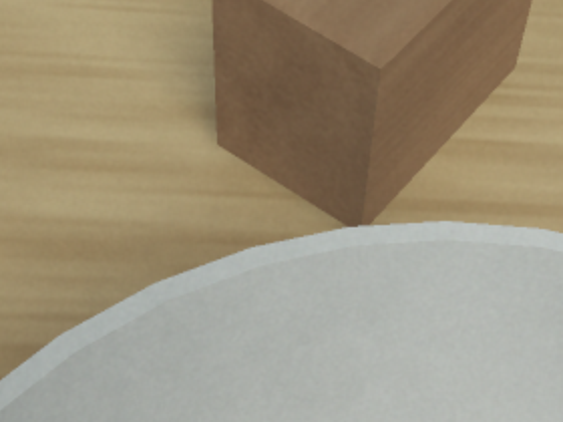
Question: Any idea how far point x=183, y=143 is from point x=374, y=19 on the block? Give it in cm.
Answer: ~5.7 centimetres

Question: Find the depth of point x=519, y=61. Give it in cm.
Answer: Point x=519, y=61 sits about 24.7 centimetres away.

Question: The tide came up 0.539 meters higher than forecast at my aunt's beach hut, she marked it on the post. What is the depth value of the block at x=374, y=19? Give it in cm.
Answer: 18.9 centimetres or so.

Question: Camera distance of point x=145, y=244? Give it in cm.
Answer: 21.8 centimetres or so.

